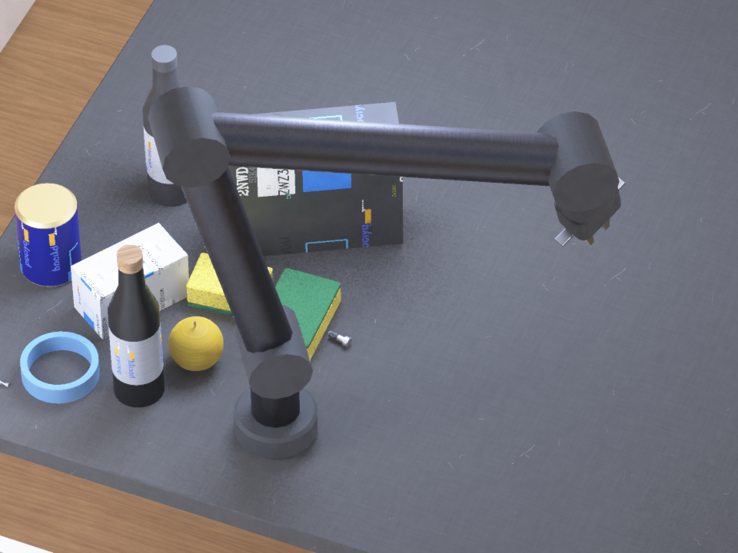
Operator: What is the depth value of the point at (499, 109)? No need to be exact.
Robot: It's roughly 5.6m from the lens.
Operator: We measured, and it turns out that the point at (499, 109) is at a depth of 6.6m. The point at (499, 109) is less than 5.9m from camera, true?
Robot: no
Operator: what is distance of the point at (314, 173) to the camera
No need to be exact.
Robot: That's 6.3m.
